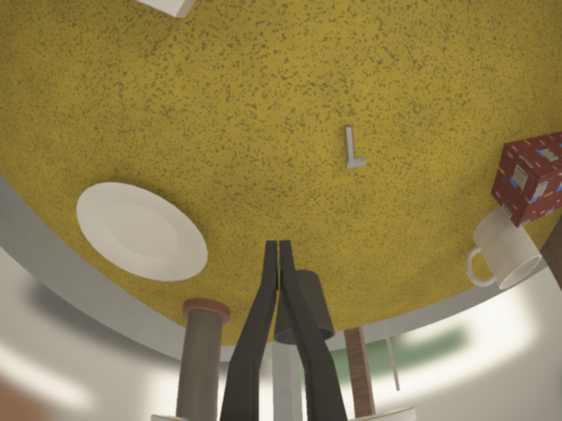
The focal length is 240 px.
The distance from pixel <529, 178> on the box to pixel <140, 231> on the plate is 44.4 cm.
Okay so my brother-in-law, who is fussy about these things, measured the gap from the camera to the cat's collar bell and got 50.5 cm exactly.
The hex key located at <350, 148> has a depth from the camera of 19.3 cm.
